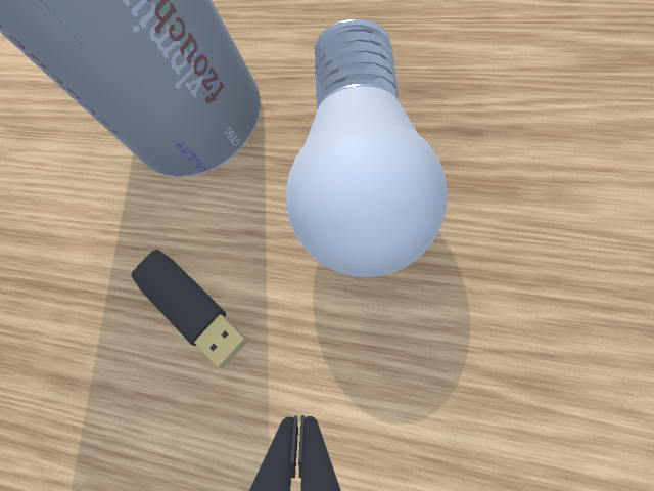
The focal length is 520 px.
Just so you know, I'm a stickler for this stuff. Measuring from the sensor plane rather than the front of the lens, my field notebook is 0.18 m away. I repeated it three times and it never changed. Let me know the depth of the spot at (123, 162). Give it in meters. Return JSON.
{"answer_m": 0.203}
